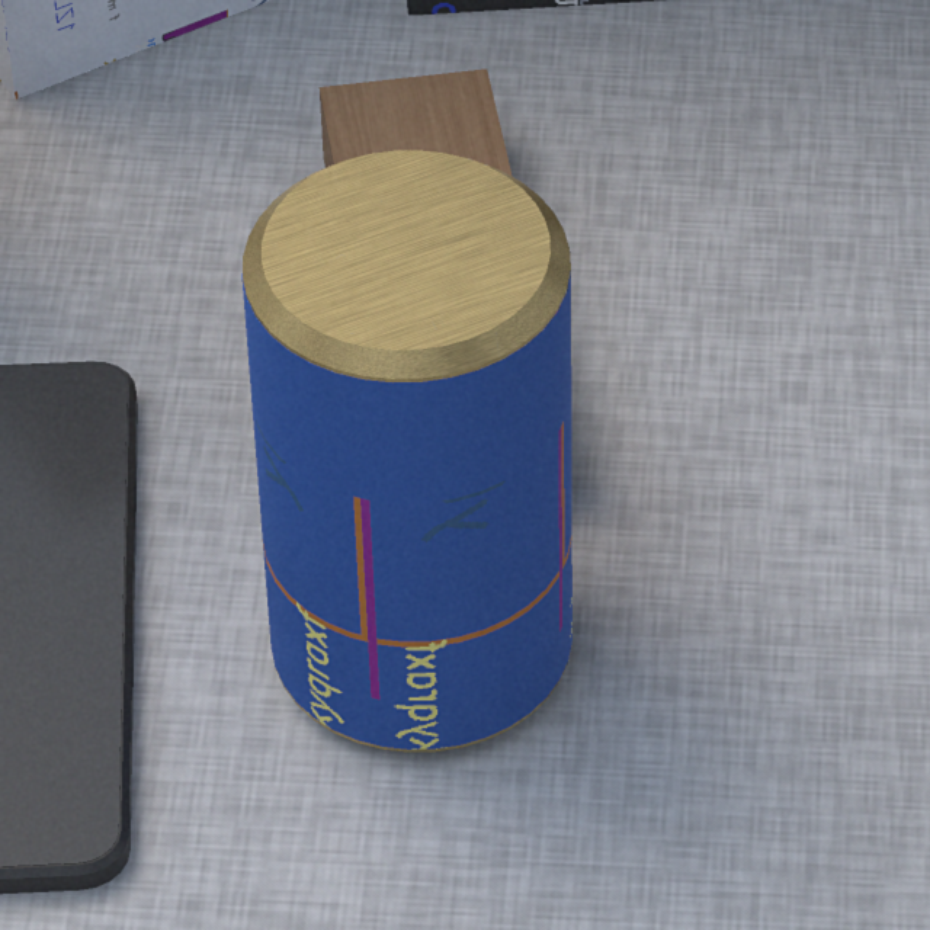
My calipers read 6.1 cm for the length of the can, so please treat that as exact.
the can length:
6.1 cm
